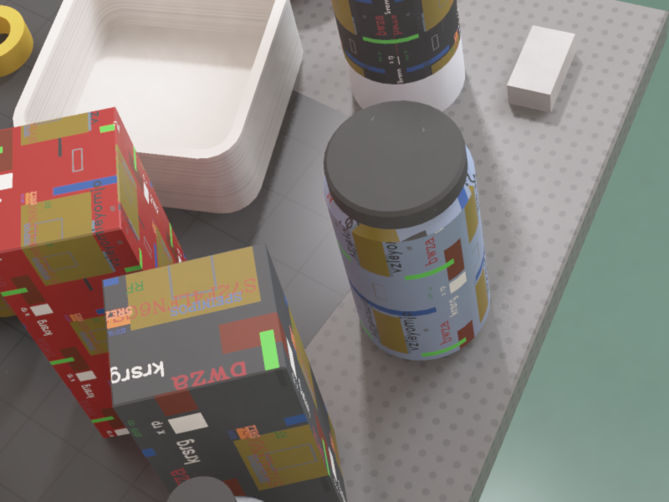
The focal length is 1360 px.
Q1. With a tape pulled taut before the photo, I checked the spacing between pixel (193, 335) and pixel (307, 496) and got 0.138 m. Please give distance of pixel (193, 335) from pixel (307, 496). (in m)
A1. 0.138 m

